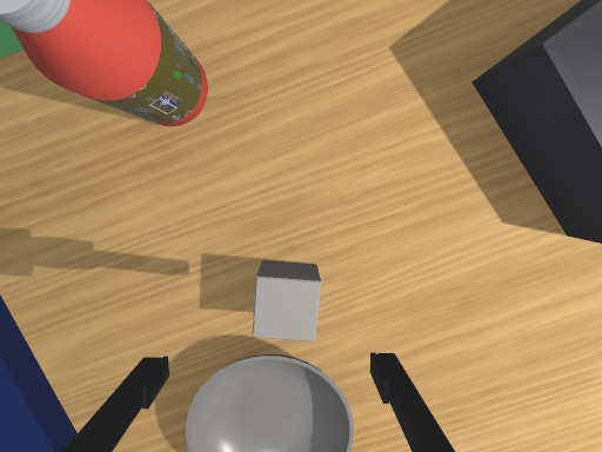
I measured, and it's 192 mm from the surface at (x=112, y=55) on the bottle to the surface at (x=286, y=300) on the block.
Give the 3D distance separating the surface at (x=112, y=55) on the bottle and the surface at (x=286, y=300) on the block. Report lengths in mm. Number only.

192

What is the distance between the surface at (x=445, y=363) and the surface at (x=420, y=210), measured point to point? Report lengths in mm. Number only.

160

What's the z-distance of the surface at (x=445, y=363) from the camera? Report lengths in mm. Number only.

320

